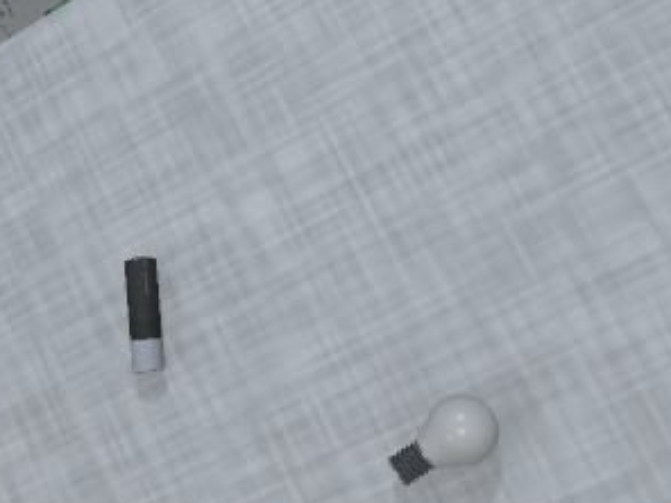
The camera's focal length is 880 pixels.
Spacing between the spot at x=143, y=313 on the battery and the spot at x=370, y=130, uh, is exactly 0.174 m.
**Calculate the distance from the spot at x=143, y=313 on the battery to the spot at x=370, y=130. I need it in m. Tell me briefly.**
Straight line: 0.174 m.

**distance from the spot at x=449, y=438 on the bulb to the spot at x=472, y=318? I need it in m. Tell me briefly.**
It comes to 0.075 m.

